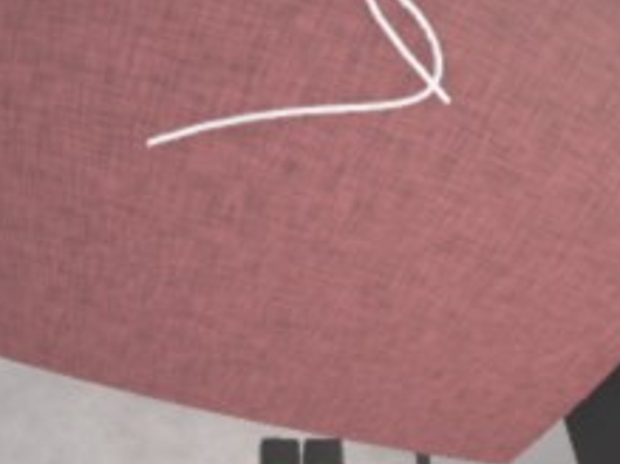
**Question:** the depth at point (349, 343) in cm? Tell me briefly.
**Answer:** Point (349, 343) is at a depth of 44.2 centimetres.

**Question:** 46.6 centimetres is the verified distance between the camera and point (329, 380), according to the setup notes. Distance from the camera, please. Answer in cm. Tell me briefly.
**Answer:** The z-distance from the camera to point (329, 380) is 46.6 centimetres.

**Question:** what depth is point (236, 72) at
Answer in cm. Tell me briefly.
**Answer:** Relative to the camera, point (236, 72) sits at a depth of 30.3 centimetres.

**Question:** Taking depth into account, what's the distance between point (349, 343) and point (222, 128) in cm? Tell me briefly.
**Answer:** The vector from point (349, 343) to point (222, 128) has a length of 20.5 centimetres.

